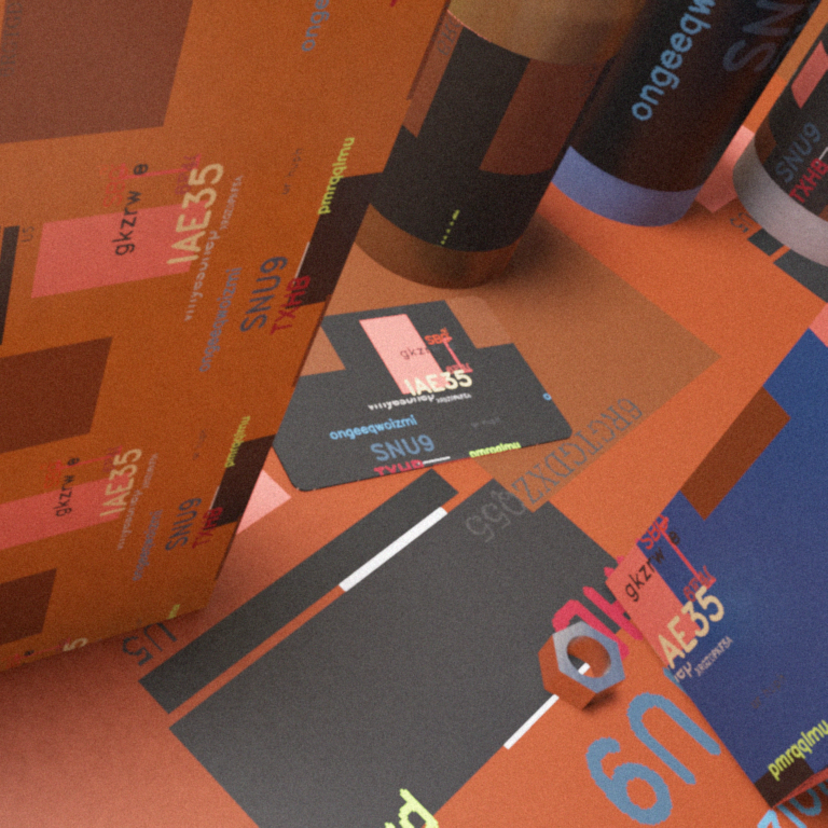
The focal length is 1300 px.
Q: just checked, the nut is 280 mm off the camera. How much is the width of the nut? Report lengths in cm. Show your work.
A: Distance = 28.0 cm (given)
Edge pixels: (545, 643), (615, 687)
Size in the image = sqrt((615 - 545)**2 + (687 - 643)**2) = 83 px
Actual size = distance * size in the image / focal length = 28.0 * 83 / 1300 = 1.8 cm
